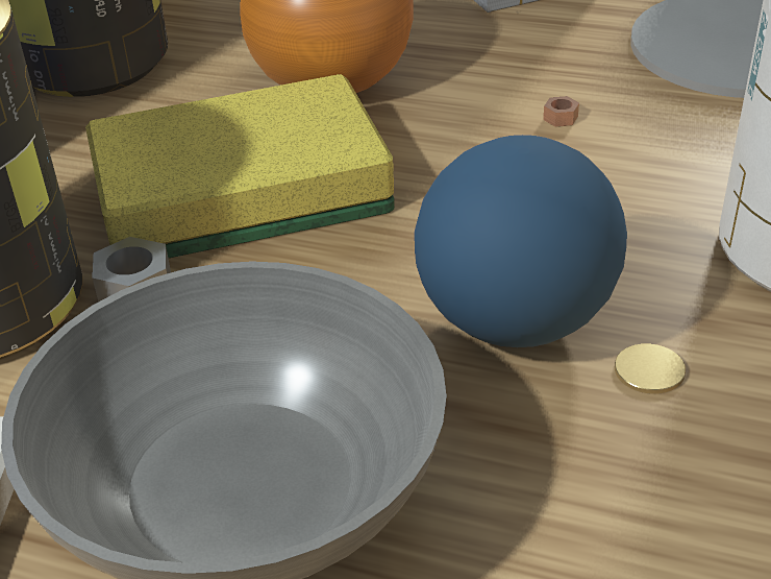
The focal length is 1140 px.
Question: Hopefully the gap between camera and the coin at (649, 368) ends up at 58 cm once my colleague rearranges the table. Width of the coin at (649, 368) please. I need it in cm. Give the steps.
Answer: Depth ≈ 36.0 cm
Opposite edges: (615, 369), (685, 369)
Size in the image = 685 − 615 = 70 px
Real size = depth × size in the image / focal length = 36.0 × 70 / 1140 = 2.2 cm
